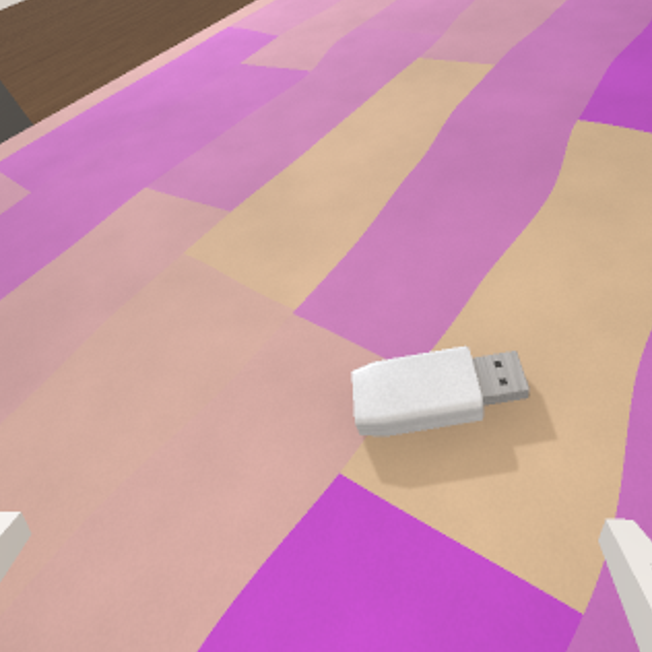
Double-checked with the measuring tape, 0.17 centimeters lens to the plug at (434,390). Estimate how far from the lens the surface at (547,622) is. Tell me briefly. 9.2 centimeters, roughly.
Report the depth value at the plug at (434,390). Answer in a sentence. 0.17 centimeters can't be right. It looks like about 11.9 centimeters.
